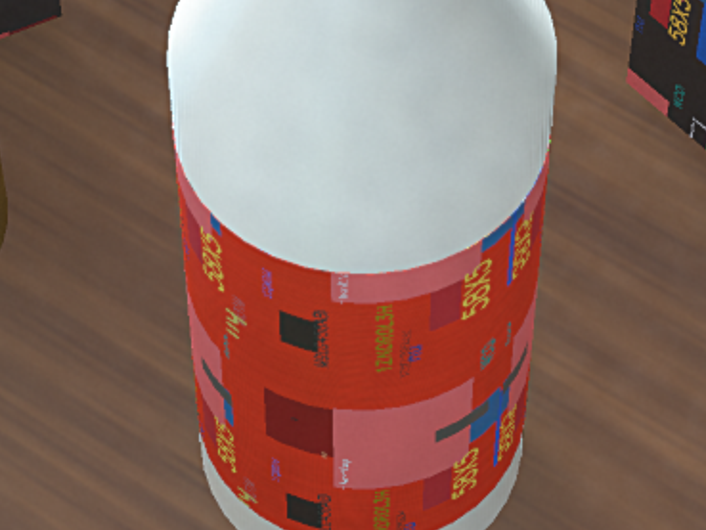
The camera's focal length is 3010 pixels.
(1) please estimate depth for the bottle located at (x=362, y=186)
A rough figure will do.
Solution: The bottle located at (x=362, y=186) sits about 50 cm away.
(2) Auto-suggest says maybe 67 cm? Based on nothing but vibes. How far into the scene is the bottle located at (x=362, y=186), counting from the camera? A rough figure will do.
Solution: I'd say 50 cm.
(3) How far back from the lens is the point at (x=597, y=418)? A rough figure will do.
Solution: Estimated at 64 cm.
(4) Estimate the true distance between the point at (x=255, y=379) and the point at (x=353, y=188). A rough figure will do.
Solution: ~7 cm
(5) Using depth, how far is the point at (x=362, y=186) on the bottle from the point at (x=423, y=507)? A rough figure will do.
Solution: Approximately 11 cm.
